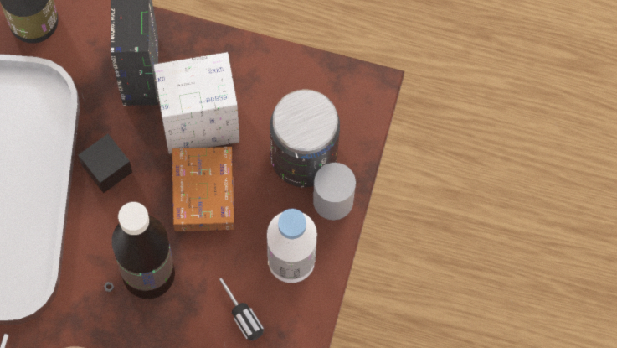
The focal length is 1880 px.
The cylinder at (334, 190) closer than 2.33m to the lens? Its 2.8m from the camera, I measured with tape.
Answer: no
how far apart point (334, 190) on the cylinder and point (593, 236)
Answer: approx. 1.35m
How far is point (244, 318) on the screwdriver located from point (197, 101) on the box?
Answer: approx. 0.33m
